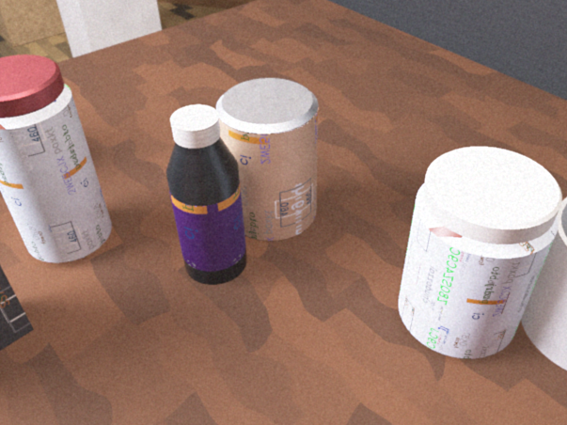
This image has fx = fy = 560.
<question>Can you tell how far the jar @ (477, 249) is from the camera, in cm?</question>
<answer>Estimated at 30 cm.</answer>
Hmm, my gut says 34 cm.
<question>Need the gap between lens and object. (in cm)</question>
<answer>30 cm from the camera.</answer>
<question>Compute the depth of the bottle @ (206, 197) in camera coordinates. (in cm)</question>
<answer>Close to 36.4 cm.</answer>
